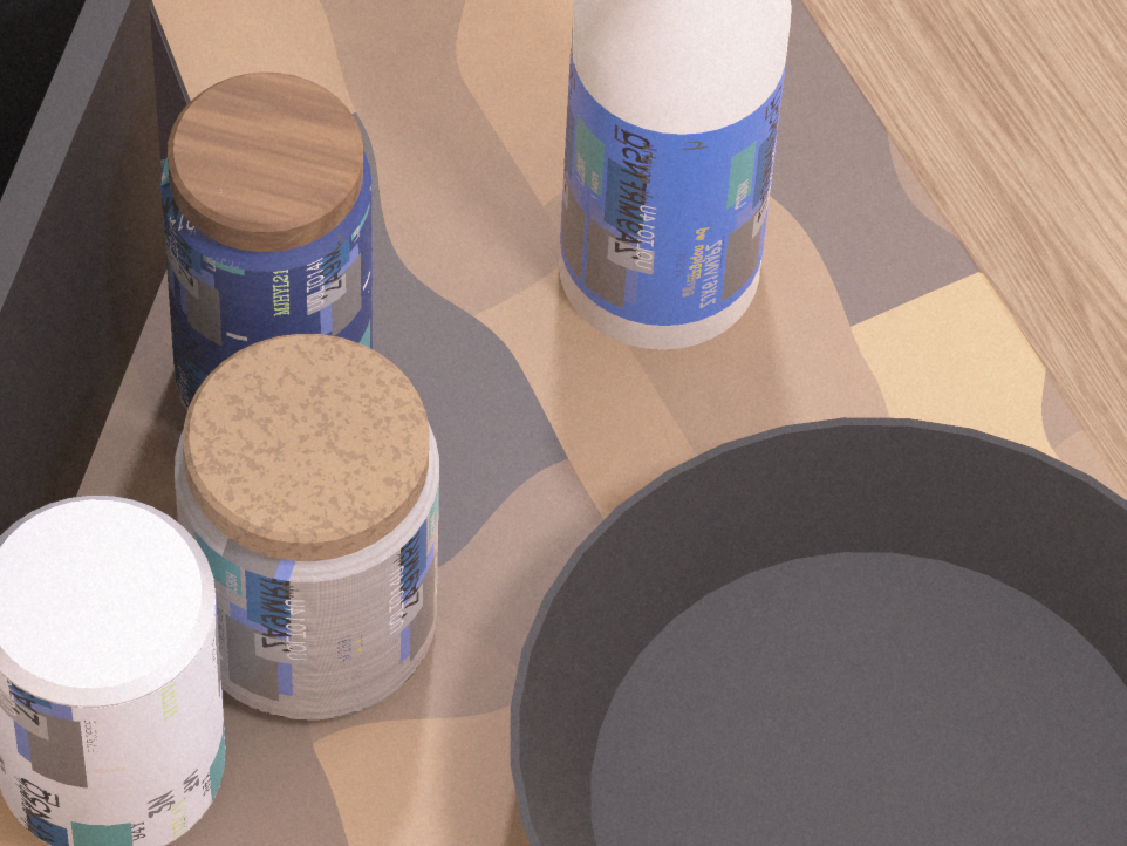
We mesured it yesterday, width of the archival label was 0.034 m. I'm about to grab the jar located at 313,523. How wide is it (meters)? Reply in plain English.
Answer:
Probably around 0.08 m.
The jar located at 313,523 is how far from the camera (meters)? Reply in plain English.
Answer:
I'd estimate 1.44 m.
